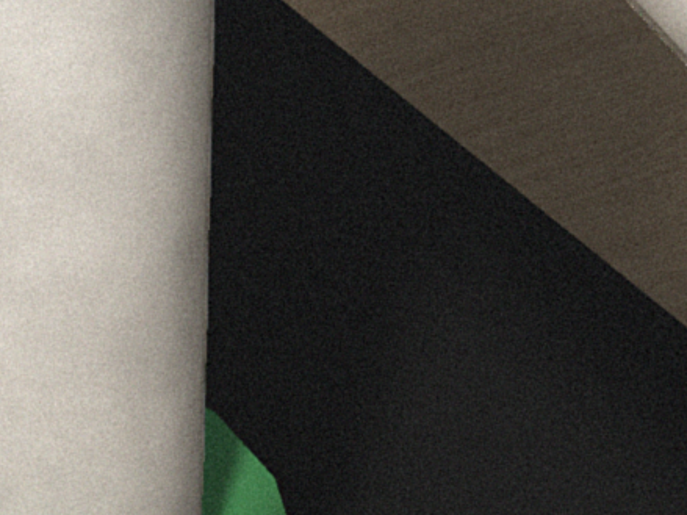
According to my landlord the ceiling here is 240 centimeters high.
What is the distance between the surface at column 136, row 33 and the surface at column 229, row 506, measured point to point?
17.6 centimeters
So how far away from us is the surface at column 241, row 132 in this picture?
144.2 centimeters
